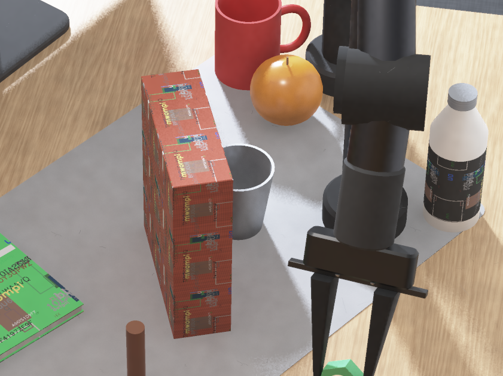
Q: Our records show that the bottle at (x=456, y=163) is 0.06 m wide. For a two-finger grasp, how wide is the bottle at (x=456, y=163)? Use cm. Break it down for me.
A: Real size = 6.0 cm, as given
No estimate is needed, so the answer is 6.0 cm.
